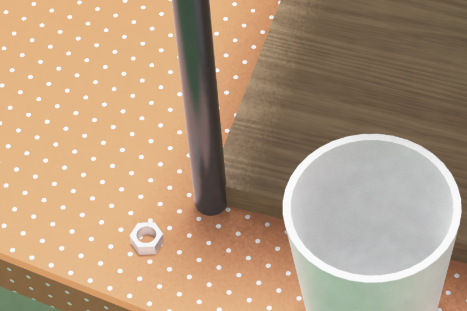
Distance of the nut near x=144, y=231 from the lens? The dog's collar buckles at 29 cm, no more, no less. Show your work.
Actual size ≈ 1.4 cm
Edge pixels: (130, 239), (162, 237)
Size in pixels = sqrt((162 - 130)^2 + (239 - 237)^2) = 32 px
Focal length ≈ 2220 px
Depth = focal length * actual size / size in pixels = 2220 * 1.4 / 32 = 97.1 cm
